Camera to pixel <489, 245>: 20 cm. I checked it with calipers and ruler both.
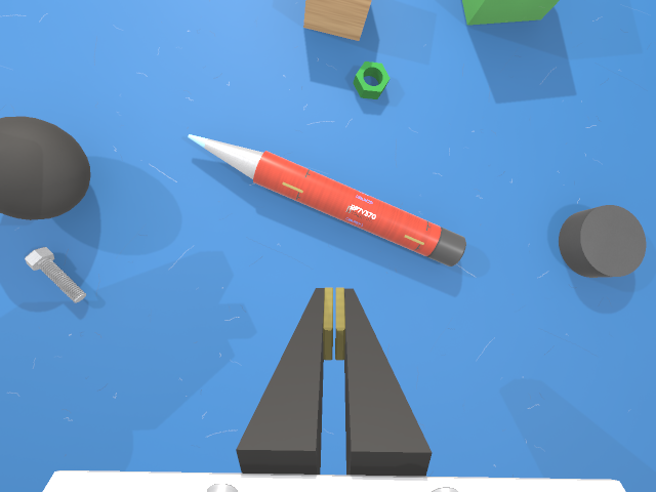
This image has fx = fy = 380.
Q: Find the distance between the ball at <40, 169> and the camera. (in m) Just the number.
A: 0.142
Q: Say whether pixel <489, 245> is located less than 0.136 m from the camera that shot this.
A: Nope.
